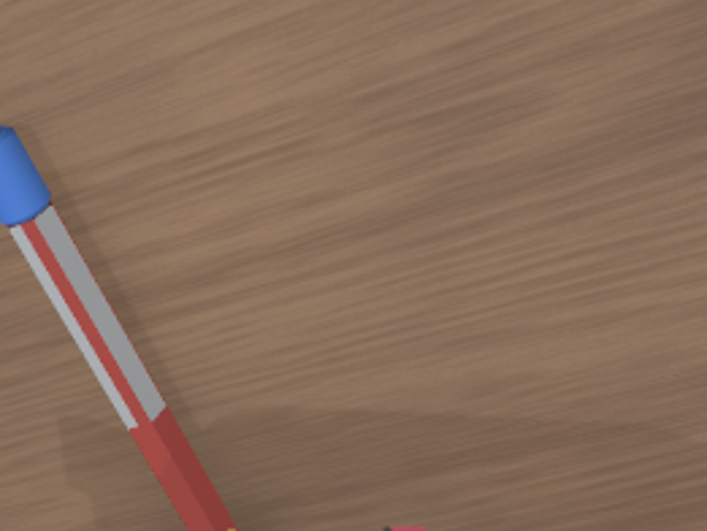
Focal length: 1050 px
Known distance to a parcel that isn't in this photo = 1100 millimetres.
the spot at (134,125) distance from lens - 168 millimetres
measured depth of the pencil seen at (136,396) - 184 millimetres
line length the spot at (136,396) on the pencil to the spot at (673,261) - 94 millimetres
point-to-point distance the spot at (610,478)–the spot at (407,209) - 68 millimetres
